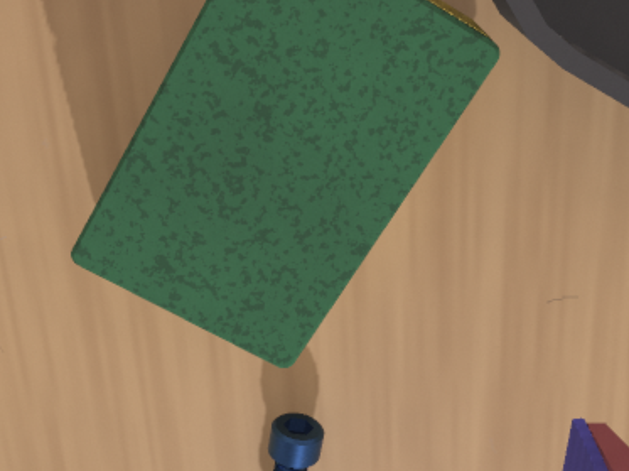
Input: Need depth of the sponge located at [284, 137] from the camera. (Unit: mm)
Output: 213
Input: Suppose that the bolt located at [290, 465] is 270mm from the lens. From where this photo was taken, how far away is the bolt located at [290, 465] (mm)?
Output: 270
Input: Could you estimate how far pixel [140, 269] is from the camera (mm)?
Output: 228
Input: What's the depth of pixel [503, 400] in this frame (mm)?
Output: 281
